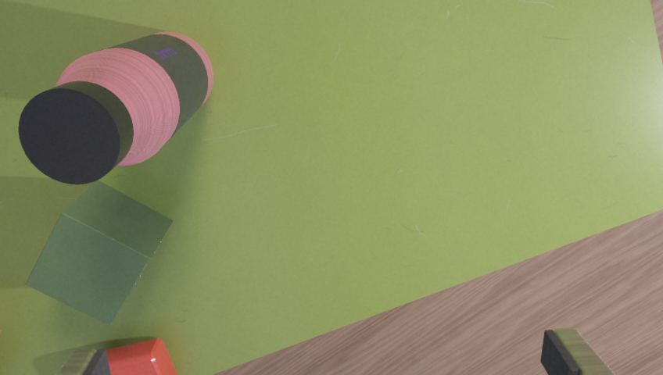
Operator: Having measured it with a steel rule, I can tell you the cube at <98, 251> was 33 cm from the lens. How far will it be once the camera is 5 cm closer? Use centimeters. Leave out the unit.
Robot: 28
